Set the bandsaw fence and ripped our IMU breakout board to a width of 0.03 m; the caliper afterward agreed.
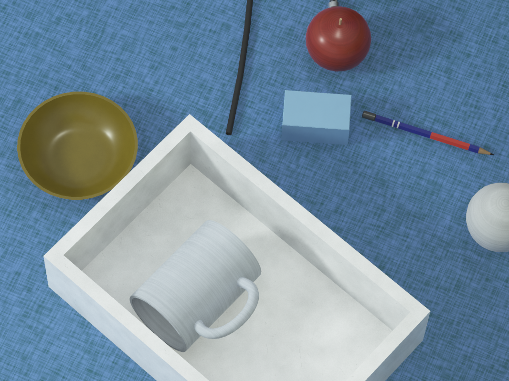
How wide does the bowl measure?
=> approx. 0.12 m
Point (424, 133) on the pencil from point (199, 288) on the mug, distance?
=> approx. 0.3 m
